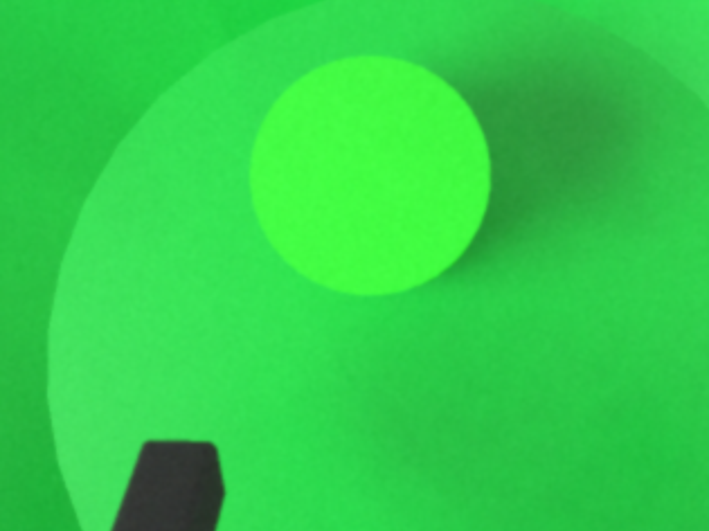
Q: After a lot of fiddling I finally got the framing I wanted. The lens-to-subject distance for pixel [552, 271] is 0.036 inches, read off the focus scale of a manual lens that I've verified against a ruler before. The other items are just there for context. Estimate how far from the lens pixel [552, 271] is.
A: That 0.036 inches doesn't fit this picture. I'd estimate 4.5 inches.
